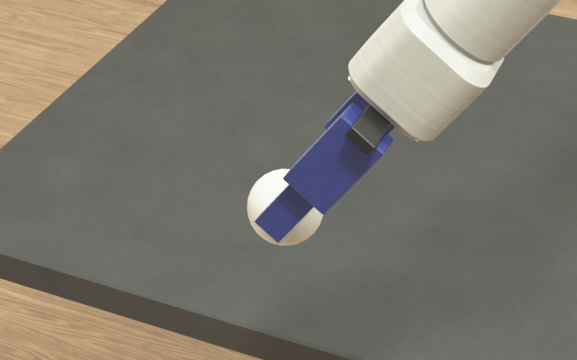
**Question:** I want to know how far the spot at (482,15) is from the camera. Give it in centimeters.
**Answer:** 62.1 cm

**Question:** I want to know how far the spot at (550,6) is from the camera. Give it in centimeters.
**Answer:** 62.4 cm

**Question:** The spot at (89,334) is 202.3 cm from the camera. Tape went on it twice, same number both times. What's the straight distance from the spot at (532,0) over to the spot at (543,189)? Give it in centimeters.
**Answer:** 53.8 cm

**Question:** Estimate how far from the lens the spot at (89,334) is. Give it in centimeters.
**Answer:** 202.3 cm

